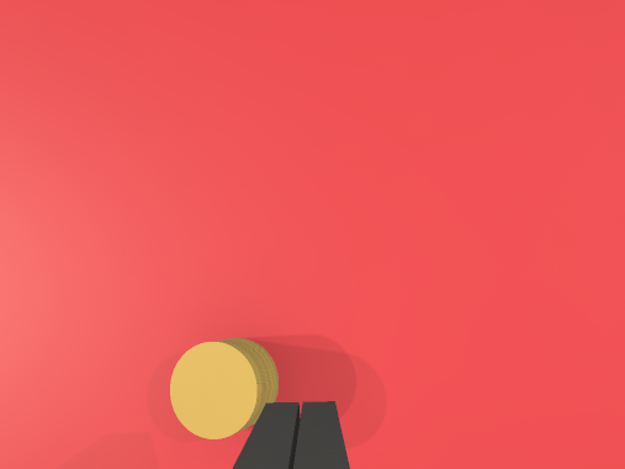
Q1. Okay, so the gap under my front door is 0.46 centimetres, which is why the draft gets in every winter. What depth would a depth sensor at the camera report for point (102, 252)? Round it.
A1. About 27 centimetres

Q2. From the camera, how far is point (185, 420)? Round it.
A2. About 23 centimetres

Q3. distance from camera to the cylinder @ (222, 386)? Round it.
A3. About 22 centimetres

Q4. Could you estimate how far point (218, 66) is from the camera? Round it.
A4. About 26 centimetres

